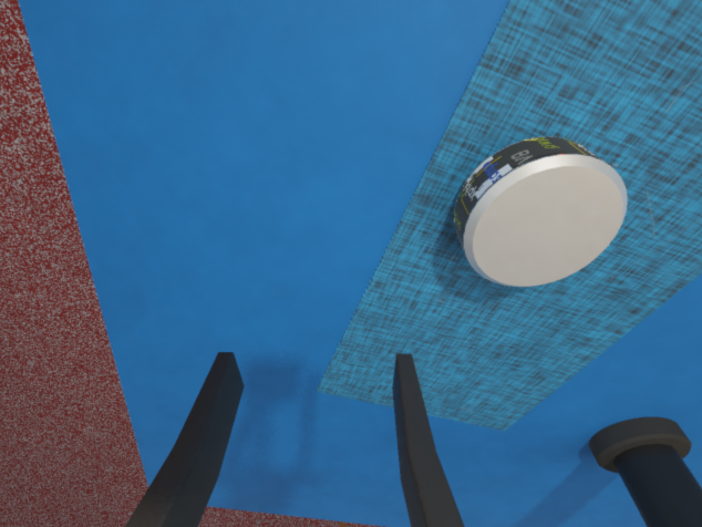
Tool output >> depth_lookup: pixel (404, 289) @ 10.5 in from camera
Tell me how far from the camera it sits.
It's 10.5 in away.
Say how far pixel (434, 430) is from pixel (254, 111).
It comes to 14.2 in.
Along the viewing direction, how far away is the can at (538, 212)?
The depth is 7.4 in.
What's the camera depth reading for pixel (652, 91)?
That's 7.3 in.
